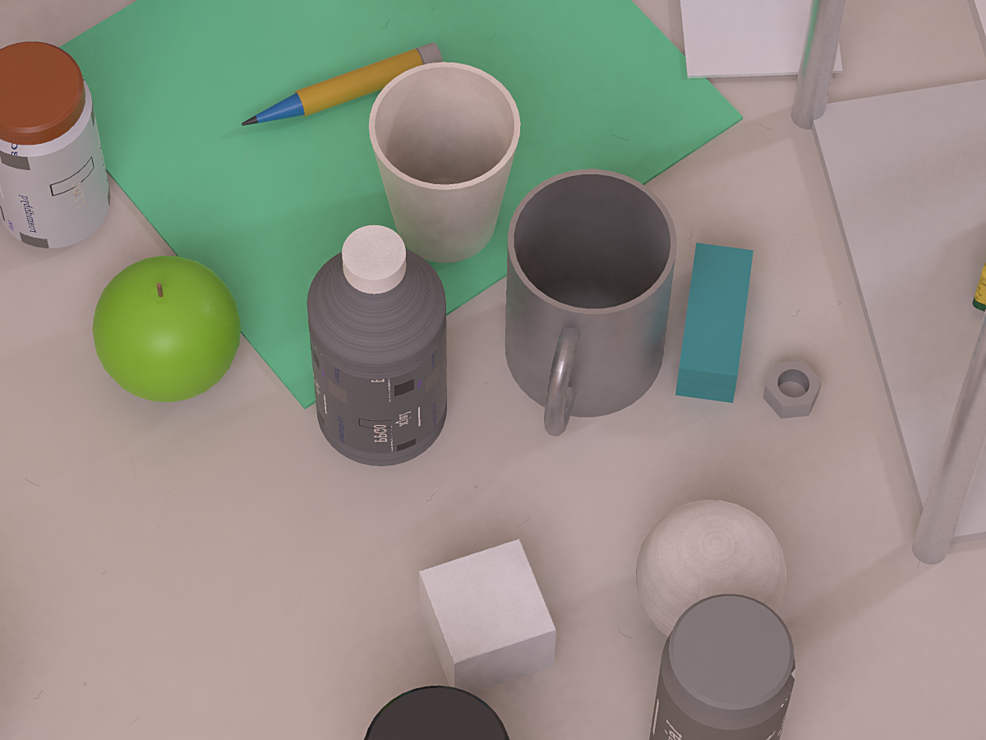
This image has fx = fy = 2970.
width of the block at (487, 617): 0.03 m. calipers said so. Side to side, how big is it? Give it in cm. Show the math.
Physical size ≈ 3.0 cm (your figure)
No estimate is needed, so the answer is 3.0 cm.
